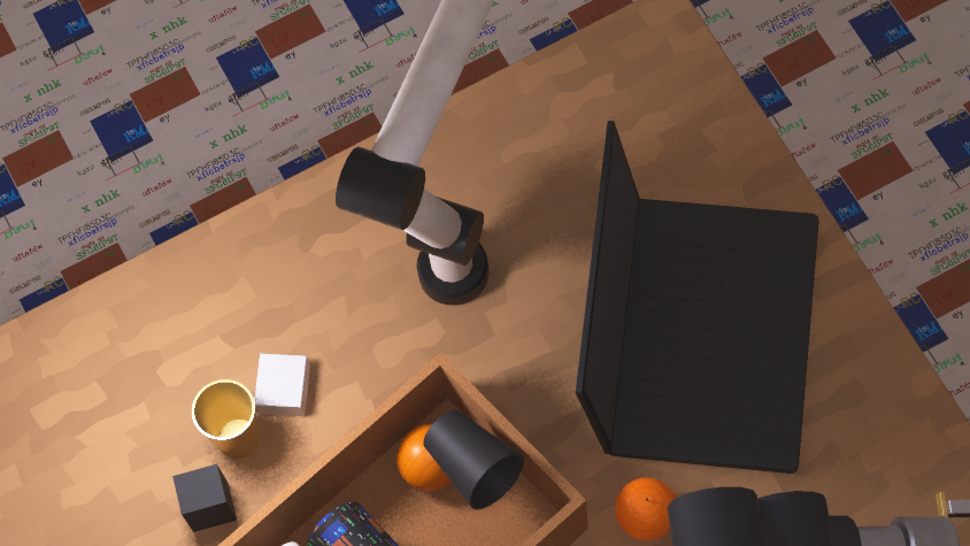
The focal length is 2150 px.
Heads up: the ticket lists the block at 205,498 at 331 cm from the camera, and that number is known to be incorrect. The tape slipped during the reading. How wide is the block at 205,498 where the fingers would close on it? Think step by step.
Depth ≈ 263.1 cm
Endpoints: (180, 504), (228, 491)
Size in the image = √((228 - 180)² + (504 - 491)²) = 50 px
True size = depth × size in the image / focal length = 263.1 × 50 / 2150 = 6.1 cm
